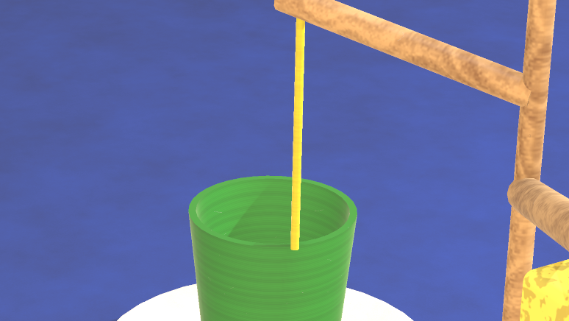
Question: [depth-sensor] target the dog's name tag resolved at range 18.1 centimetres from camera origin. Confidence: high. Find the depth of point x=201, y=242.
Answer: about 62 centimetres

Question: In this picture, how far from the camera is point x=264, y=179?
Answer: about 66.3 centimetres

